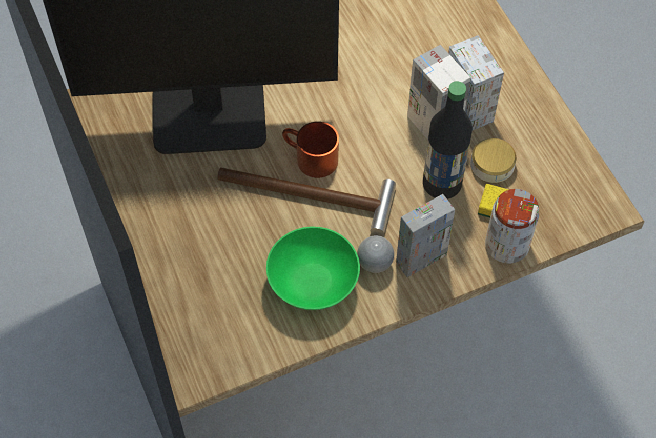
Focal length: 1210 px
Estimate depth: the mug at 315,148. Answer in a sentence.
Its depth is about 2.36 m.

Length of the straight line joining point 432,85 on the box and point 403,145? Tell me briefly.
Roughly 0.18 m in a straight line.

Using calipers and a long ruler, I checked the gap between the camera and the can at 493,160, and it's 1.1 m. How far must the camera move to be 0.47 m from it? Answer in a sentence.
Going by the figure you gave, it's 0.63 m.

